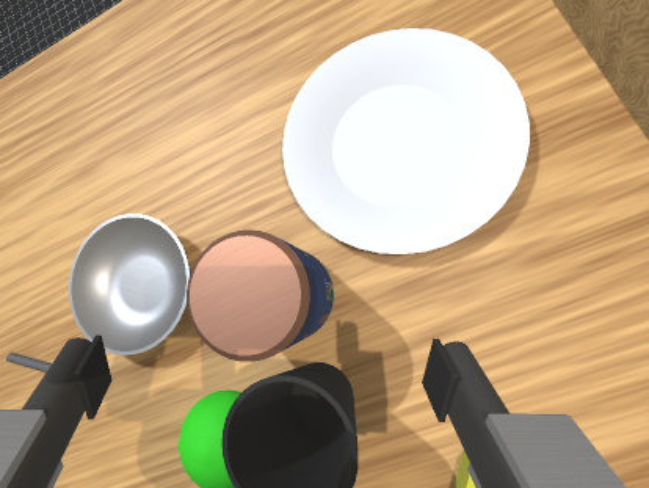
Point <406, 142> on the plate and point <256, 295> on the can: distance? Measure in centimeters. The Euclidean distance from point <406, 142> on the plate to point <256, 295> on the can measures 18.3 cm.
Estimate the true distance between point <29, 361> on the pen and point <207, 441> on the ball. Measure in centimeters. The distance from point <29, 361> on the pen to point <207, 441> on the ball is 22.4 cm.
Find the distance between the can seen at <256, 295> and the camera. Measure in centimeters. Along the camera's viewing axis, the can seen at <256, 295> is 21.4 cm out.
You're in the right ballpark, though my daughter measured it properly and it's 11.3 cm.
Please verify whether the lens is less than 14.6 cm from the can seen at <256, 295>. yep
